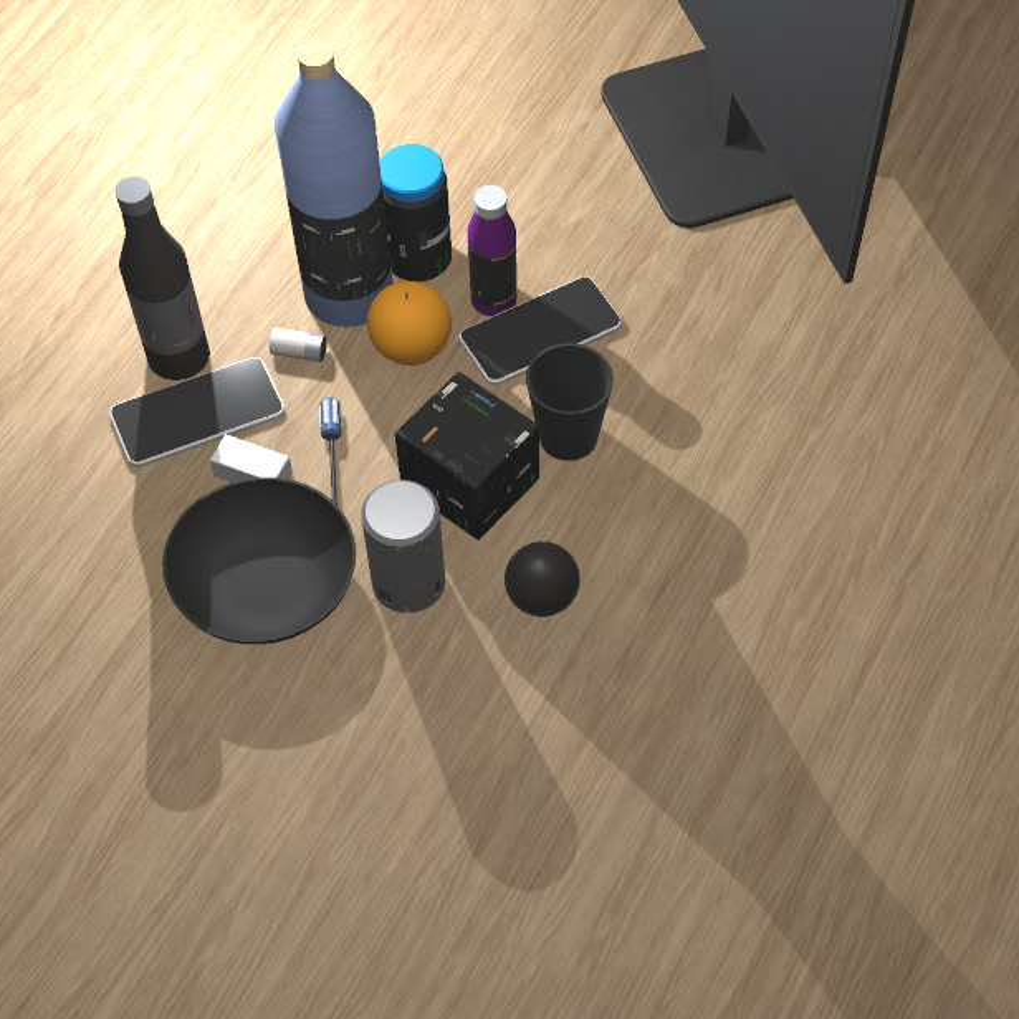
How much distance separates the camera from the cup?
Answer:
1.75 meters
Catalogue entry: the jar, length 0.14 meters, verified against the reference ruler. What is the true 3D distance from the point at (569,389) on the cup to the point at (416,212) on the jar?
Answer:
0.23 meters
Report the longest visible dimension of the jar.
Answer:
0.14 meters
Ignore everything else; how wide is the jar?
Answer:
0.06 meters
